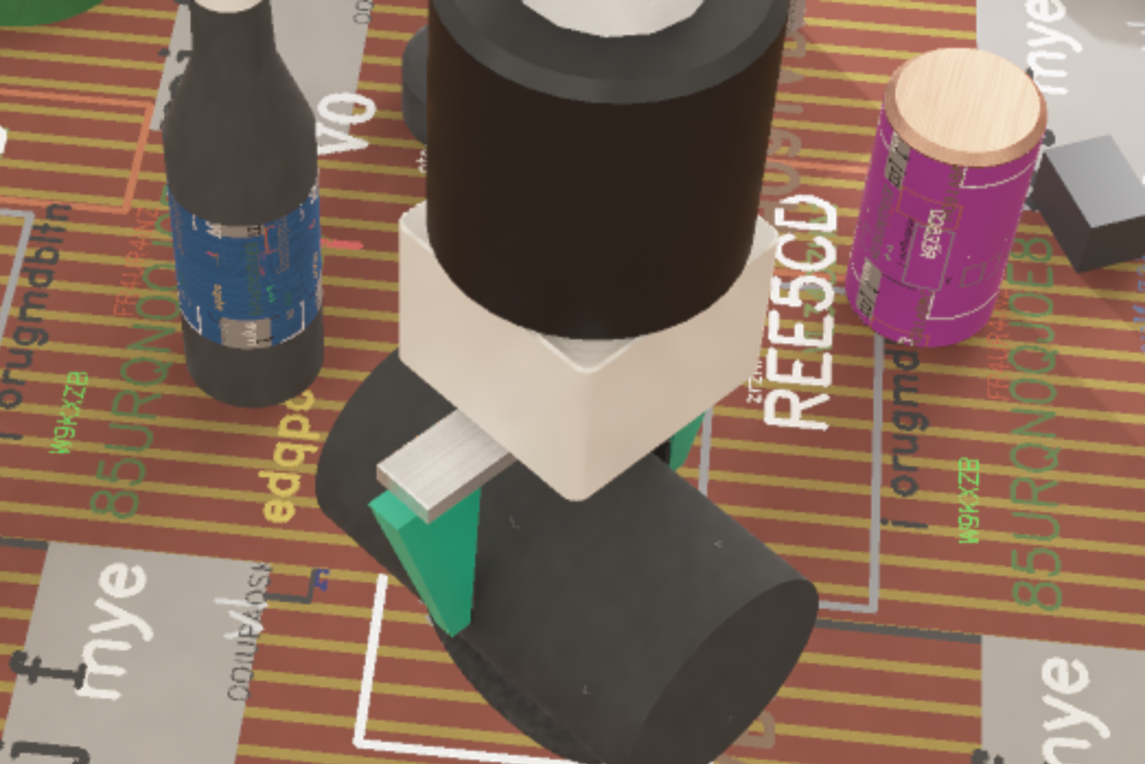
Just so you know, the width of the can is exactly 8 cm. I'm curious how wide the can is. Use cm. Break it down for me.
Physical size ~ 8.0 cm (as stated)
There's nothing to calculate: the width is 8.0 cm.
